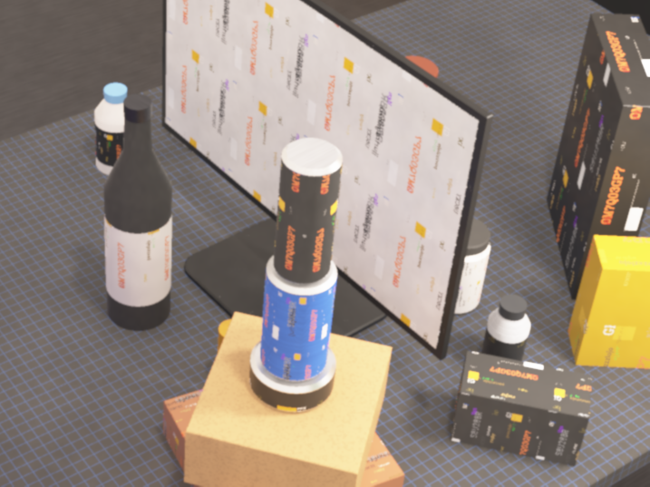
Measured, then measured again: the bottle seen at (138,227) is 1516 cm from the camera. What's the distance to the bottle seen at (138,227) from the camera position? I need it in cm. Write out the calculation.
1516 cm can't be right, so I'll go by the picture.
True size ≈ 7.4 cm
Opposite edges: (104, 212), (171, 212)
Apparent size = 171 - 104 = 67 px
Focal length ≈ 1370 px
Distance = focal length × true size / apparent size = 1370 × 7.4 / 67 = 151.3 cm
